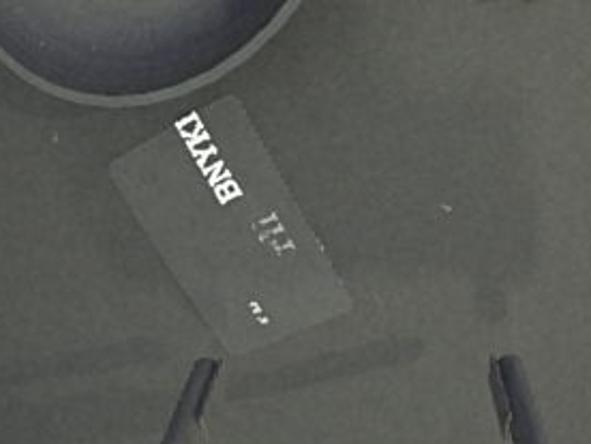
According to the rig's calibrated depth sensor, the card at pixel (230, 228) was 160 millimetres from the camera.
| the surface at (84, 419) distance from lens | 202 millimetres |
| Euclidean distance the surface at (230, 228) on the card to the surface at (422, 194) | 55 millimetres |
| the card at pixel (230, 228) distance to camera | 160 millimetres |
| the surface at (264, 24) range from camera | 116 millimetres |
